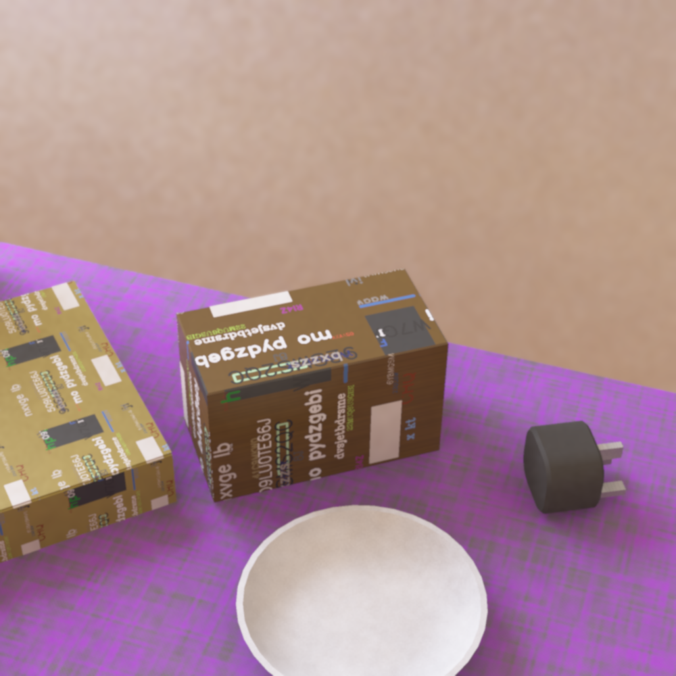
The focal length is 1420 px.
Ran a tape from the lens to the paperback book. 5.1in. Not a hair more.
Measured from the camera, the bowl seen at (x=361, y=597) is 27.1in away.
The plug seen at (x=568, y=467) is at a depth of 28in.
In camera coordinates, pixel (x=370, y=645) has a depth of 26.2in.
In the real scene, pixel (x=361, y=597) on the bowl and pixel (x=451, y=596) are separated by 1.7in, point to point.
